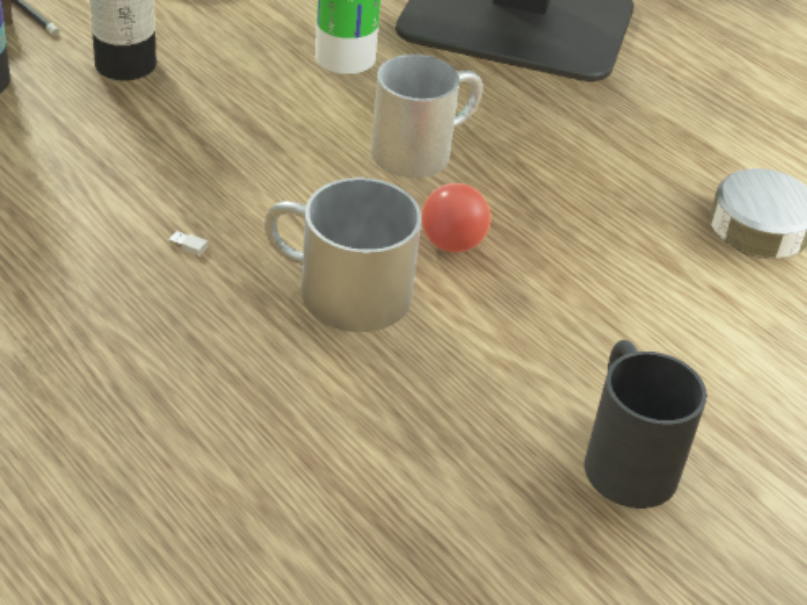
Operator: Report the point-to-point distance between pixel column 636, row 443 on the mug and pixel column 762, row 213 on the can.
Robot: 32.2 cm
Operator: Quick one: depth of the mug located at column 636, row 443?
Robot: 90.8 cm
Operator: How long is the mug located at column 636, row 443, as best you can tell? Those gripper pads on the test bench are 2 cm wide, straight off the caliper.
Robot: 10.7 cm
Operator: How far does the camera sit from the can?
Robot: 113.6 cm
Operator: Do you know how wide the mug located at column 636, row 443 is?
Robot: 6.3 cm
